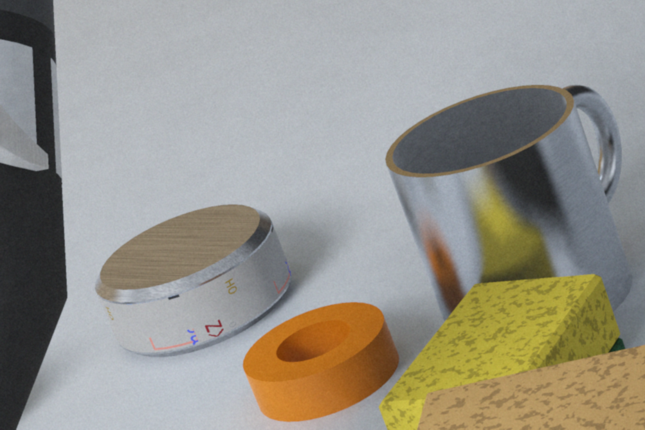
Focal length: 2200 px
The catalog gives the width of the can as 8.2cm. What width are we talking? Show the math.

True span ≈ 8.2 cm (from the question)
So the width is 8.2 cm.
